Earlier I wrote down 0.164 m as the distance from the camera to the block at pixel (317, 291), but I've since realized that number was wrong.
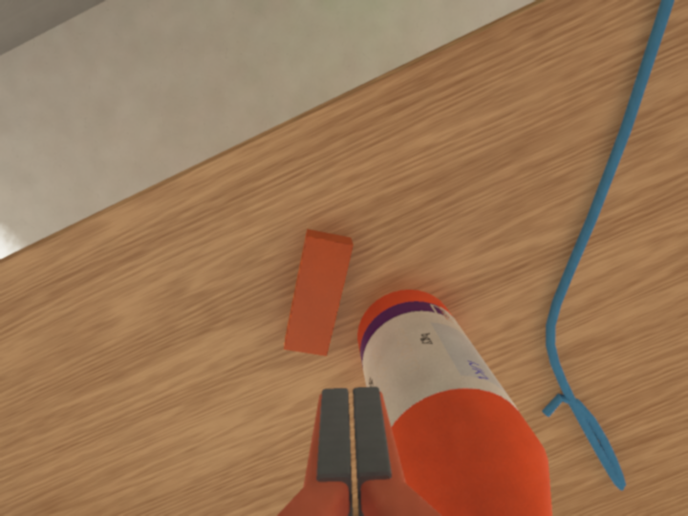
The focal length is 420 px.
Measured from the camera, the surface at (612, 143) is 0.207 m away.
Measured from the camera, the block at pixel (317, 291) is 0.207 m away.
